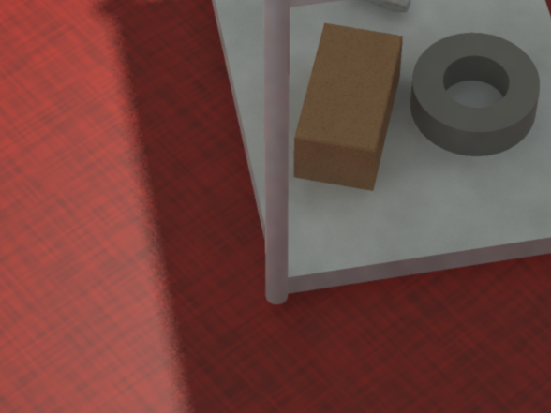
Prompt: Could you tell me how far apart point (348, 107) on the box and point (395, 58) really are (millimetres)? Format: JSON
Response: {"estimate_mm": 38}

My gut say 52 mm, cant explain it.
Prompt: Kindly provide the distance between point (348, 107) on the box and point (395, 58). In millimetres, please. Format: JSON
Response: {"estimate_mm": 38}

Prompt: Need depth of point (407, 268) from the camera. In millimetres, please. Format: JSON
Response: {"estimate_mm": 997}

